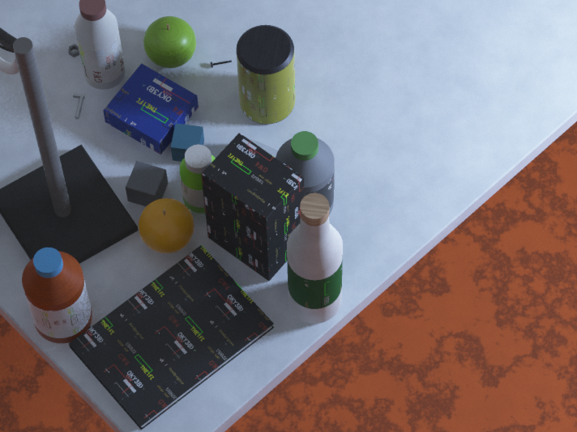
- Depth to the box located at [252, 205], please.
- 2.17 m from the camera.
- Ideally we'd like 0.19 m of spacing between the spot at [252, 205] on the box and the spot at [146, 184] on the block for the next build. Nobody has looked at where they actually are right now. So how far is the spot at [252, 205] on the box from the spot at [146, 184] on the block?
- 0.2 m
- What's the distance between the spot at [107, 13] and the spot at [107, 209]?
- approx 0.22 m
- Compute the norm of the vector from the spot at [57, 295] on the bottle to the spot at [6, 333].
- About 0.92 m apart.
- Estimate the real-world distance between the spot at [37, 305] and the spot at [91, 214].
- That's roughly 0.18 m.
